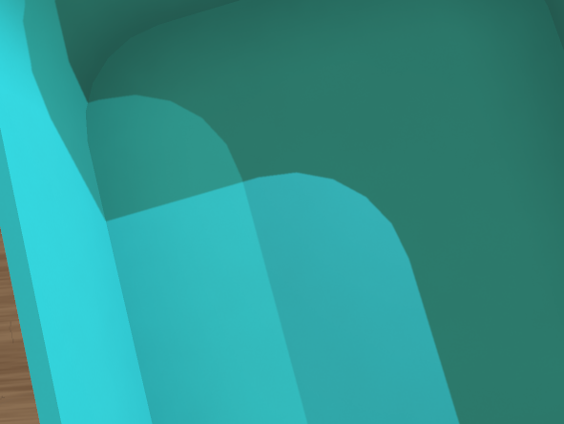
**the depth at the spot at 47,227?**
It's roughly 19 centimetres from the lens.

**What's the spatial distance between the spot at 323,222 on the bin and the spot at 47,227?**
It comes to 10.2 centimetres.

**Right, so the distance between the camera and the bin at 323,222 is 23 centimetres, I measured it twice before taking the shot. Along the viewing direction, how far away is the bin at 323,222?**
Depth: 23 centimetres.

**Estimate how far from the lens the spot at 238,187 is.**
It's 23.6 centimetres away.

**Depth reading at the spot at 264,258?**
The depth is 23 centimetres.

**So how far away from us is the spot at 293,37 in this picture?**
24.3 centimetres.

